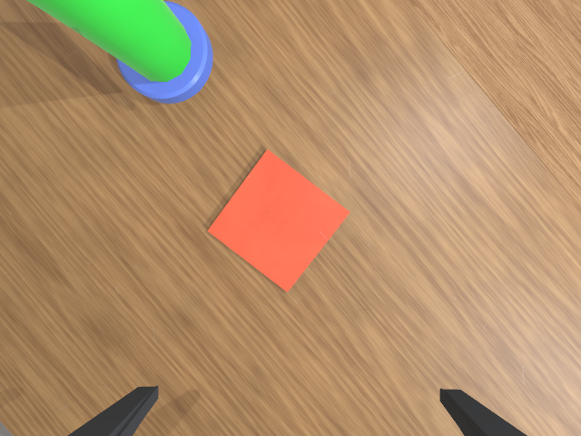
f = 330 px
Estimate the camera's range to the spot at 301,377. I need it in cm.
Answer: about 34.4cm
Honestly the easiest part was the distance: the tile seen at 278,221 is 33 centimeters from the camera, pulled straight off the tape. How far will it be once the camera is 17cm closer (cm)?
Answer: 16cm
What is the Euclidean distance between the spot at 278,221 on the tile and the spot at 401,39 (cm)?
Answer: about 21.2cm
